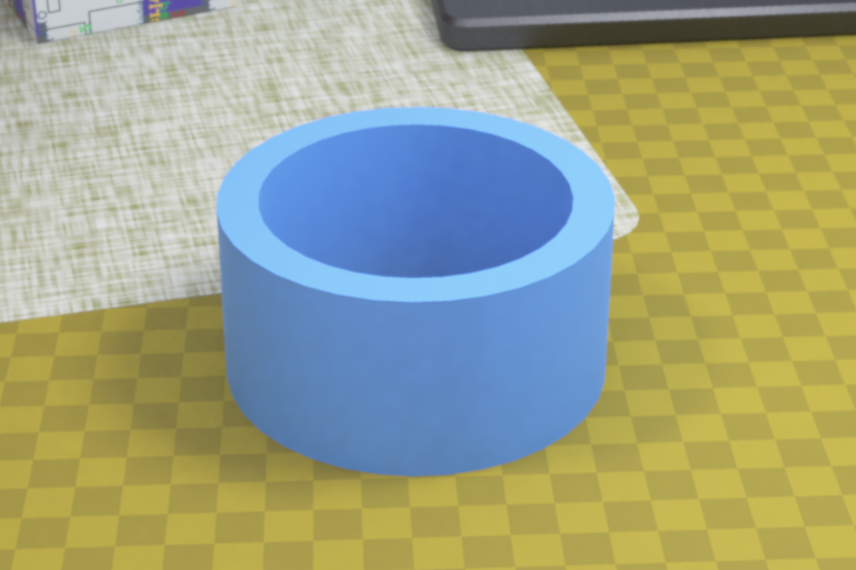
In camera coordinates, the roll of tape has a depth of 0.438 meters.
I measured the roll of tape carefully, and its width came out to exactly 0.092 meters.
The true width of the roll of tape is 0.092 meters.
